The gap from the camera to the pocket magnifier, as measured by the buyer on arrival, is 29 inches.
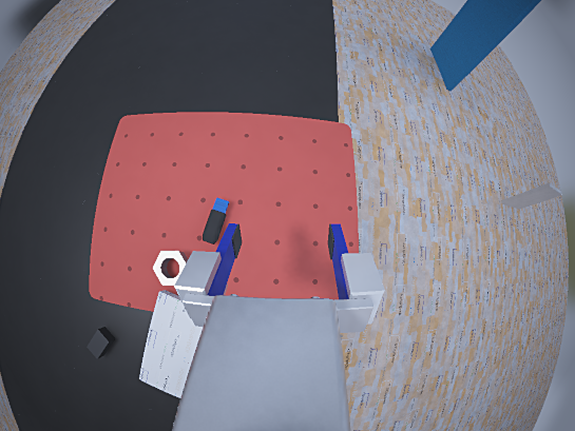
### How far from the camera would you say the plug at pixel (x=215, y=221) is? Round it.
10 inches

